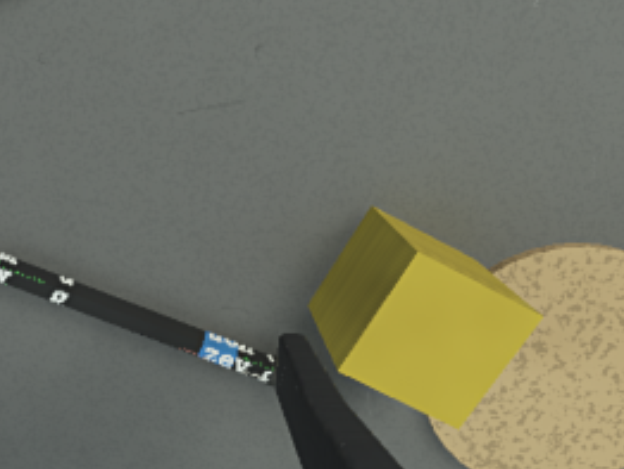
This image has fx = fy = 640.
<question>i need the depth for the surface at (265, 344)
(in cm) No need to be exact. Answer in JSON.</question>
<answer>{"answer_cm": 25}</answer>
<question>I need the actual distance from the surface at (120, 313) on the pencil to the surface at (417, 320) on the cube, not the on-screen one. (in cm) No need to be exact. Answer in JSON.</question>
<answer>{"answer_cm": 10}</answer>
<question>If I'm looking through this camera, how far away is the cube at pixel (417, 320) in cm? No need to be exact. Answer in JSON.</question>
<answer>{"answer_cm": 20}</answer>
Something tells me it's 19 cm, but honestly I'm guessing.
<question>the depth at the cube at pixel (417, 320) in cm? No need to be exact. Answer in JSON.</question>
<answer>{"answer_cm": 20}</answer>
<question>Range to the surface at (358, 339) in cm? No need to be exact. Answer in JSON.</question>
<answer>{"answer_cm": 20}</answer>
